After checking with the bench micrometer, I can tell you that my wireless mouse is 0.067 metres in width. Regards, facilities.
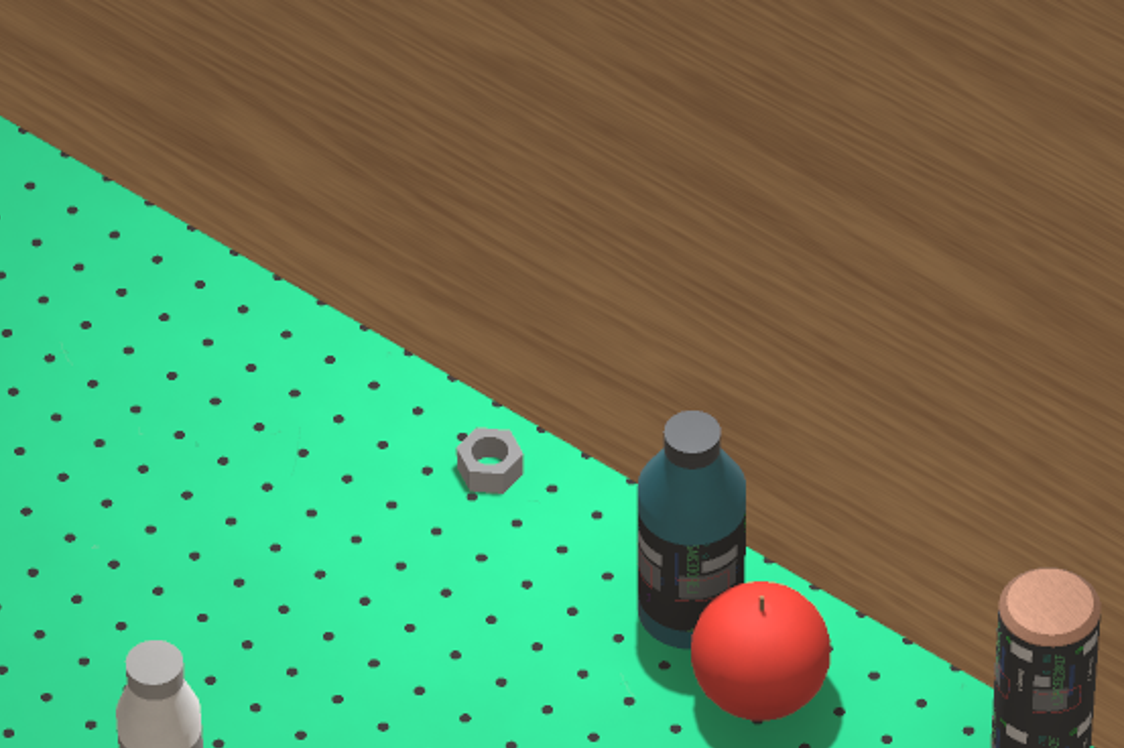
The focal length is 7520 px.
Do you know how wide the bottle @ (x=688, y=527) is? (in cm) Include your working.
Depth ≈ 400.5 cm
Opposite edges: (639, 529), (744, 529)
Size in the image = 744 - 639 = 105 px
True size = depth × size in the image / focal length = 400.5 × 105 / 7520 = 5.6 cm
